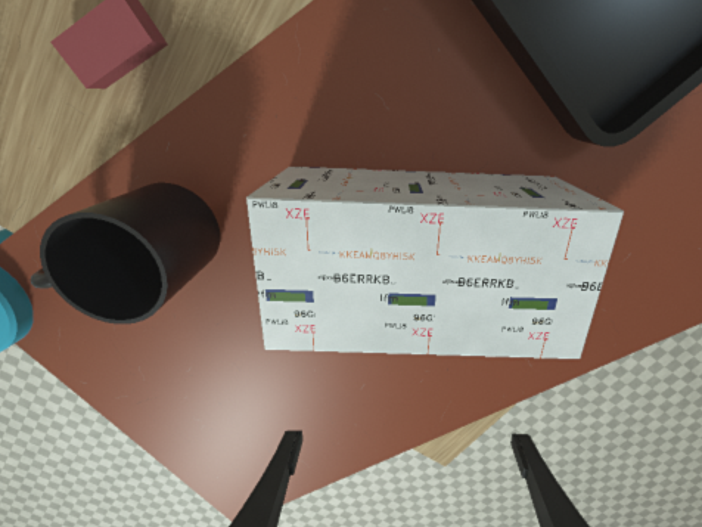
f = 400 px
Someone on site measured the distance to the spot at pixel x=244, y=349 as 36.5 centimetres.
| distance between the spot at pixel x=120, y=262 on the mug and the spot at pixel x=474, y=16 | 29.6 centimetres |
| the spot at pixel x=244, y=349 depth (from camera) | 36.5 centimetres |
